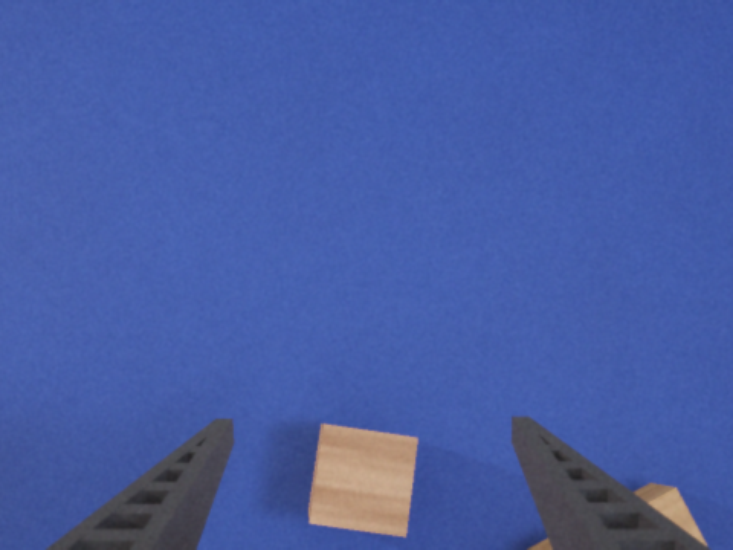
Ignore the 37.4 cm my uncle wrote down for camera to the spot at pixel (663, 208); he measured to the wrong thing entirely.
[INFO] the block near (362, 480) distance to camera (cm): 24.1
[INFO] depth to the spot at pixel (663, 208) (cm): 30.5
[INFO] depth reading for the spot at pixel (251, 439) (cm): 27.1
